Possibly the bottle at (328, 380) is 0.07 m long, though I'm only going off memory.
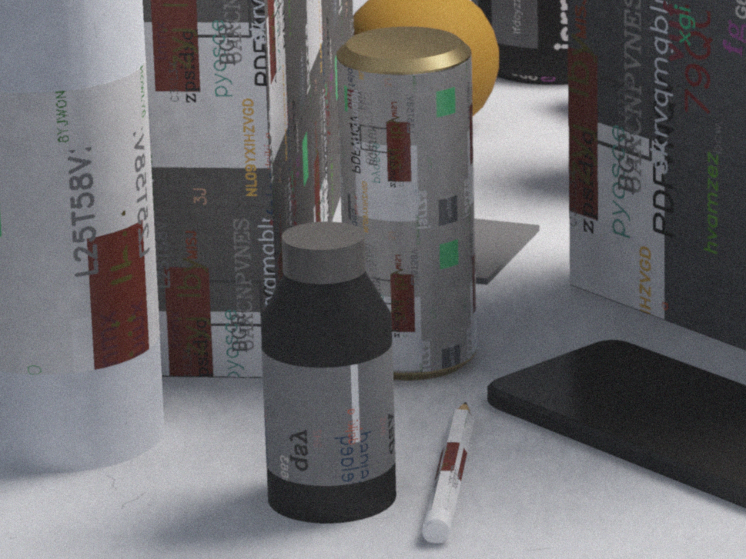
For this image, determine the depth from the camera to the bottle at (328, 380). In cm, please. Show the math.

Real span: about 10.9 cm
Edge pixels: (322, 221), (333, 522)
Span in the image = sqrt((333 - 322)^2 + (522 - 221)^2) = 301 px
Focal length: about 3530 px
Distance = focal length * real span / span in the image = 3530 * 10.9 / 301 = 127.8 cm
